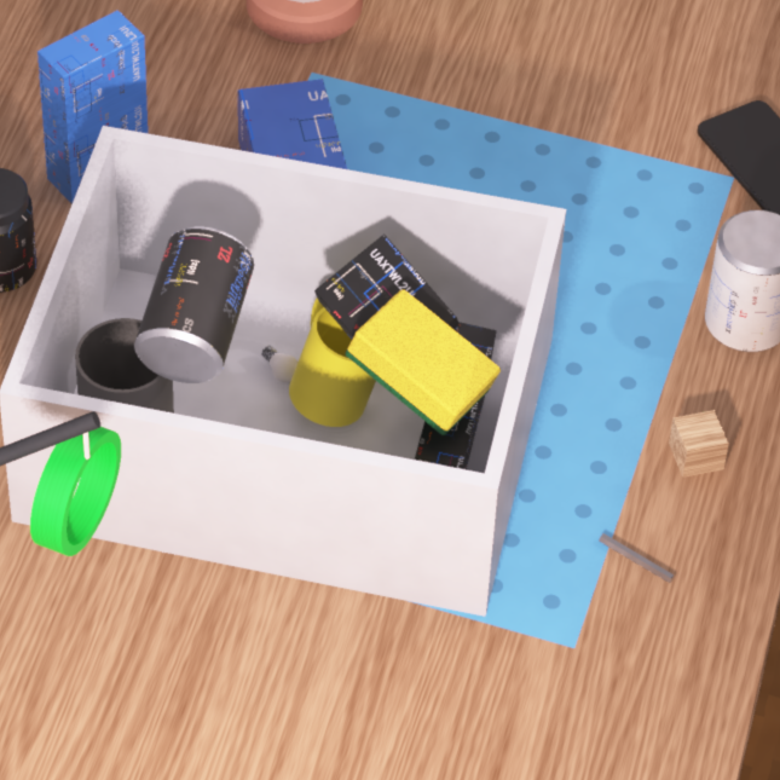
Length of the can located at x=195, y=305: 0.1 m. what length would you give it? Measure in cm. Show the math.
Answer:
Real span = 10.0 cm, as given
So the length is 10.0 cm.
